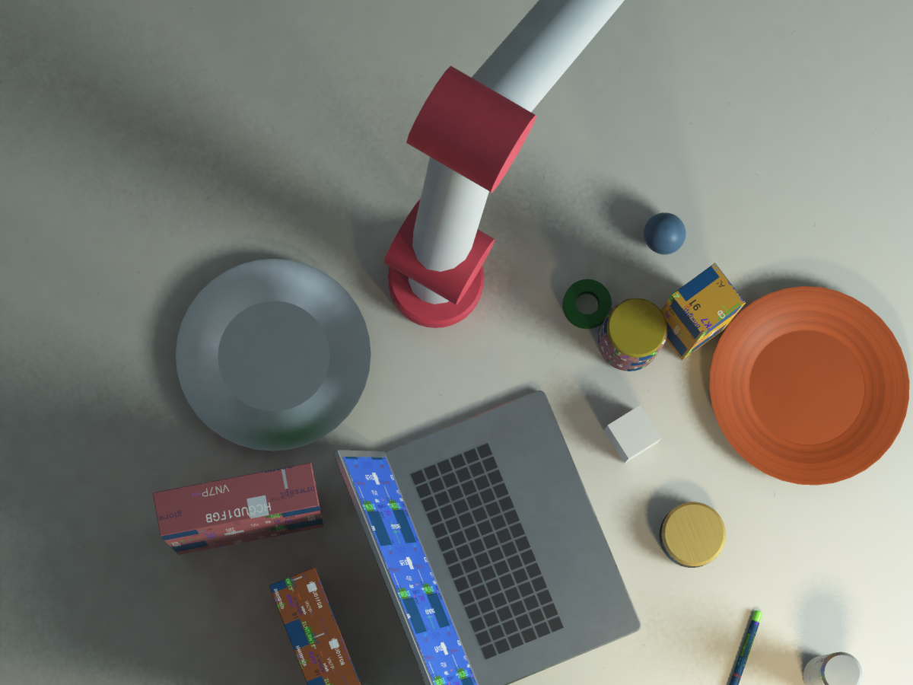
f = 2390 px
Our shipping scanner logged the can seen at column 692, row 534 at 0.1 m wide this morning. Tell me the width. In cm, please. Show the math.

True span = 10.0 cm (from the question)
So the width is 10.0 cm.
